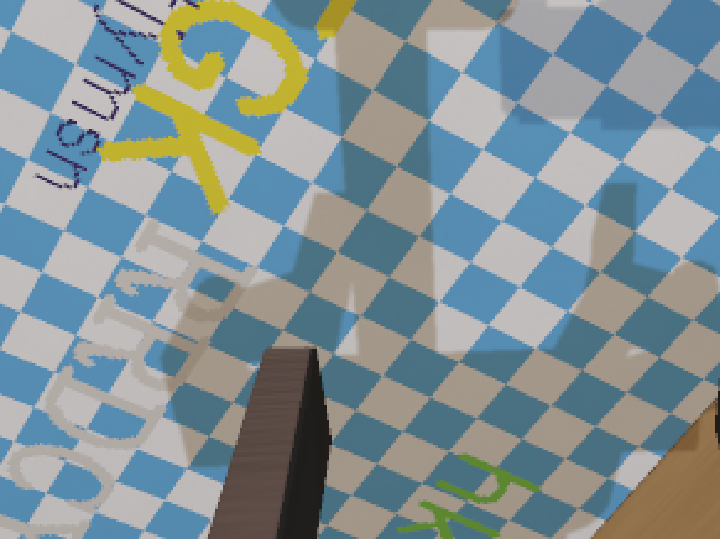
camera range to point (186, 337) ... 24.6cm.
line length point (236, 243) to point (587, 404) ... 8.2cm.
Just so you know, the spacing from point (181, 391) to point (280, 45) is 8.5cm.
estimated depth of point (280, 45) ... 20.4cm.
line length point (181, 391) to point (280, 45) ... 8.5cm.
